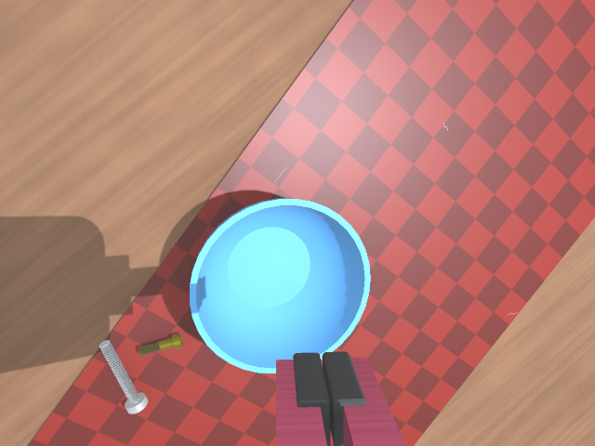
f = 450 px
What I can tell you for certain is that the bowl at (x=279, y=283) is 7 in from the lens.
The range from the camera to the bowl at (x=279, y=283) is 7 in.
